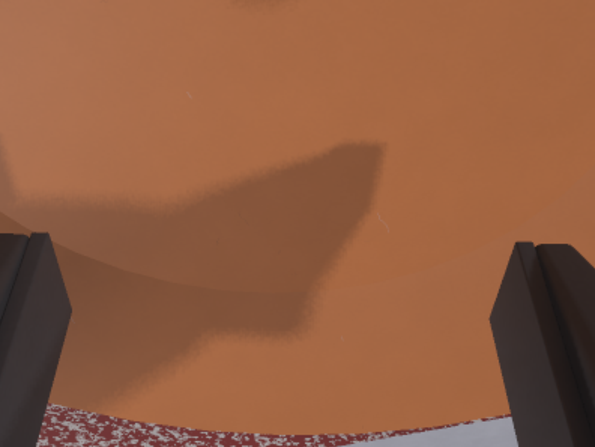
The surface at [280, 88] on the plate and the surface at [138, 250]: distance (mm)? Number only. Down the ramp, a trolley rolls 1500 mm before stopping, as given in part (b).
57
